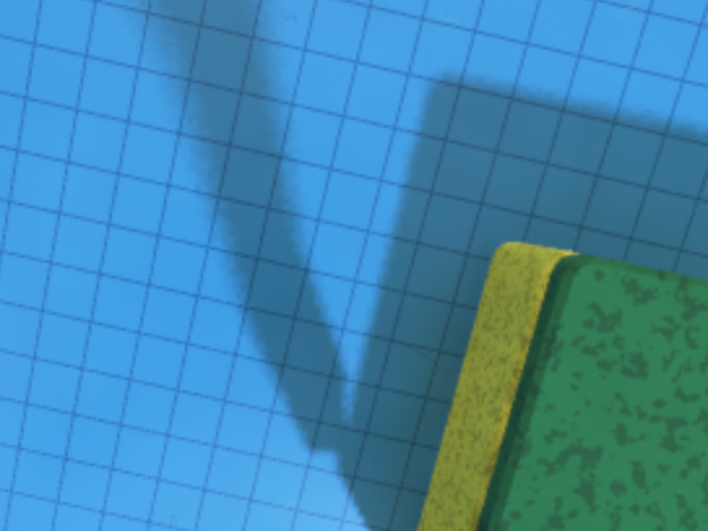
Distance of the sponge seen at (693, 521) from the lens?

About 10.1 cm.

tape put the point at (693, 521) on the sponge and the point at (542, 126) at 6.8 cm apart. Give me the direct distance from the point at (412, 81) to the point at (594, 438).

About 6.6 cm.

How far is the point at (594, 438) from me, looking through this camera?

About 10.4 cm.

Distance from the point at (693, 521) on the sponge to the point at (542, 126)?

6.8 cm.

